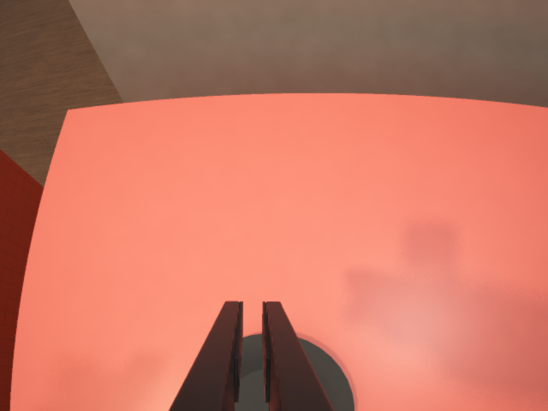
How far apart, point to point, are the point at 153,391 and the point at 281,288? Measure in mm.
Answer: Straight line: 161 millimeters.
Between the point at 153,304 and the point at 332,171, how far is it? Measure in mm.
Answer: That's roughly 234 millimeters.
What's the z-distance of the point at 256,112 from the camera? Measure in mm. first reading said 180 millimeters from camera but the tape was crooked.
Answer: 439 millimeters.
